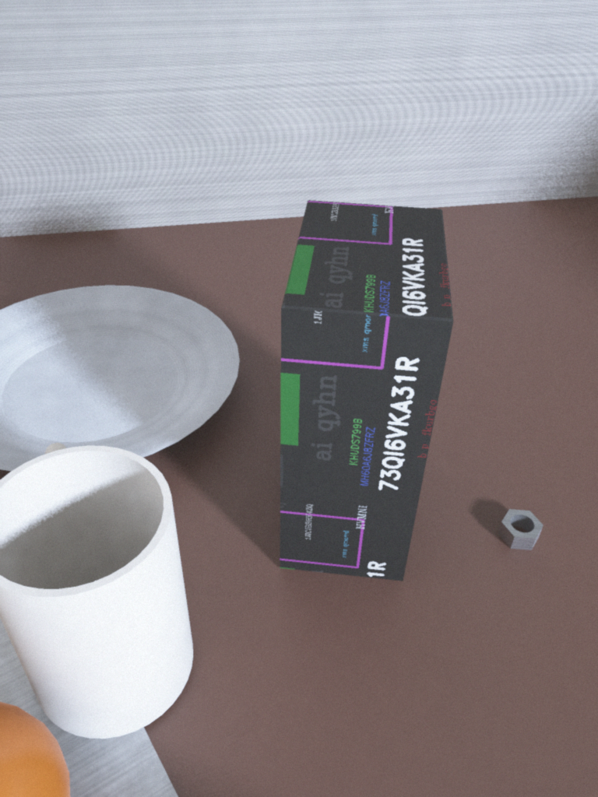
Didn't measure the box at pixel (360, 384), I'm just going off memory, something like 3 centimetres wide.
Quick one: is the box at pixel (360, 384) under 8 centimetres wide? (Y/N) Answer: Y
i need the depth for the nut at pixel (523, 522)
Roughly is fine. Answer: Roughly 38 centimetres.
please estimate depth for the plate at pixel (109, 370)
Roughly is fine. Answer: About 48 centimetres from the camera.
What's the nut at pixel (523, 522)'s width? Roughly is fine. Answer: 2 centimetres wide.
